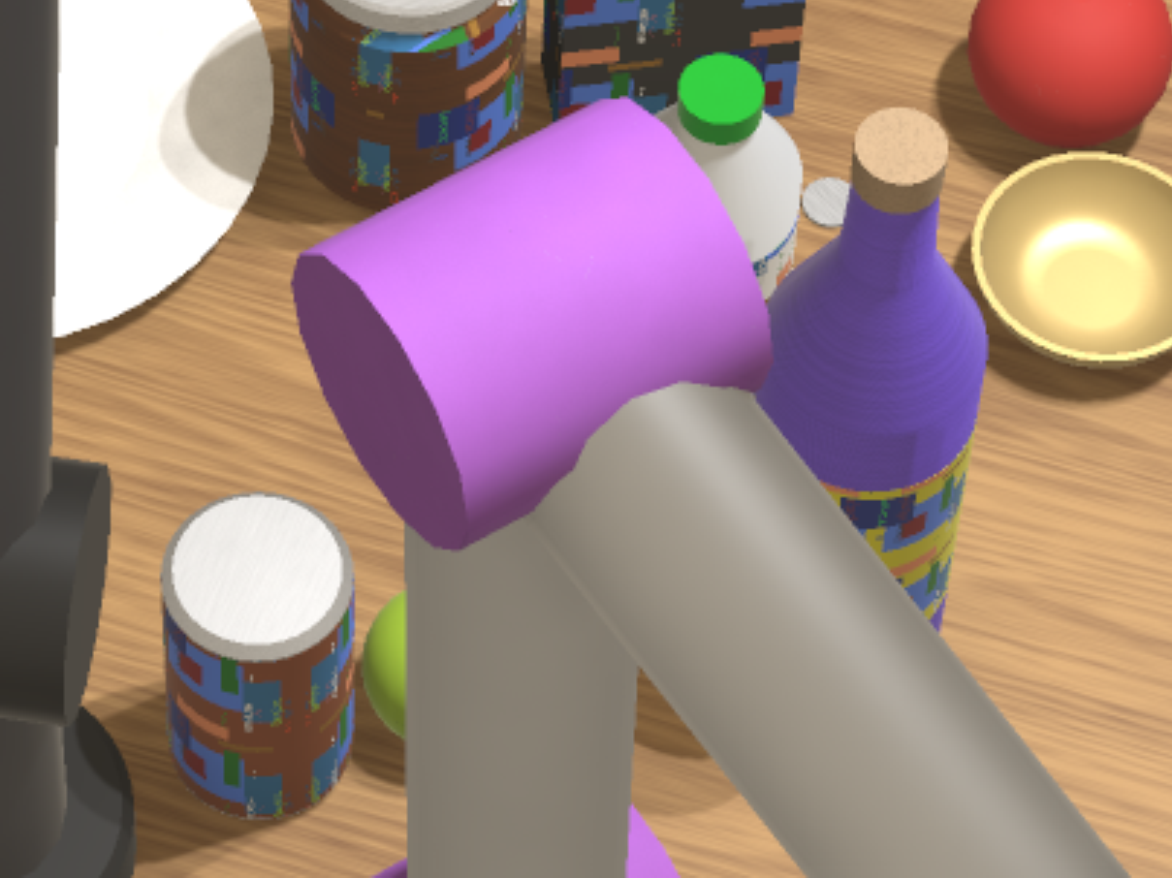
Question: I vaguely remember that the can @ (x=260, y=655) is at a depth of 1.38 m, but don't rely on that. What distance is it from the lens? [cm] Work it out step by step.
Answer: Physical span ~ 6.5 cm
Edge pixels: (164, 655), (353, 655)
Apparent span = 353 - 164 = 189 px
Focal length ~ 5680 px
Distance from the camera = focal length * physical span / apparent span = 5680 * 6.5 / 189 = 195.3 cm
